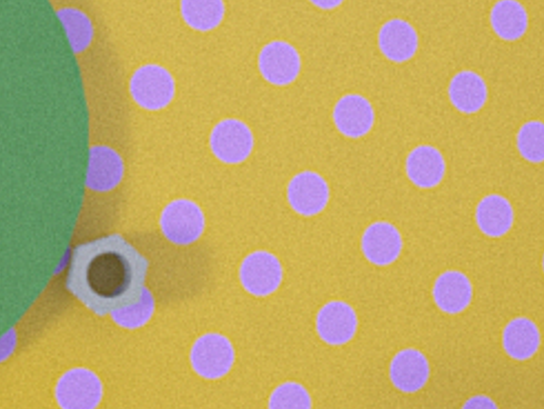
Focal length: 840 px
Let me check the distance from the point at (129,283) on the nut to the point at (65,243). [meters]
0.014 meters
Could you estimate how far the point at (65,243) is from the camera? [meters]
0.148 meters
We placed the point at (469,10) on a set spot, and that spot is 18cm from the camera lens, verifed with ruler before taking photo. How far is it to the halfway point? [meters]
0.09 meters
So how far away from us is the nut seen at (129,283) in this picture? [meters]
0.146 meters
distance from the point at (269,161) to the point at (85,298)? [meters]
0.045 meters
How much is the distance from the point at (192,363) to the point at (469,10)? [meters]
0.092 meters
